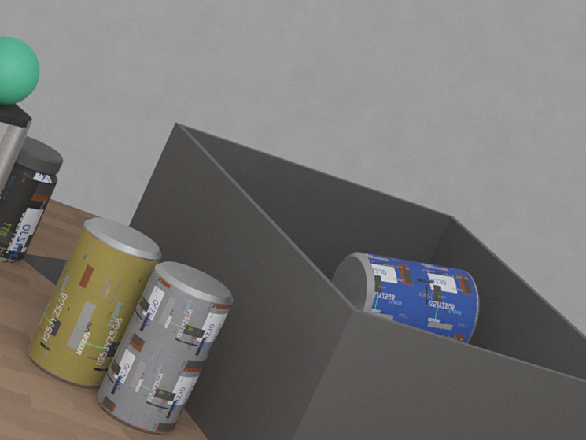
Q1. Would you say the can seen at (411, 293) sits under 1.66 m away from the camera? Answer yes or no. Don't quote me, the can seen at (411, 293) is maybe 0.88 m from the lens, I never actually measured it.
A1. No.

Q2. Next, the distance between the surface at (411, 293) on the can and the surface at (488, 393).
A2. 0.19 m.

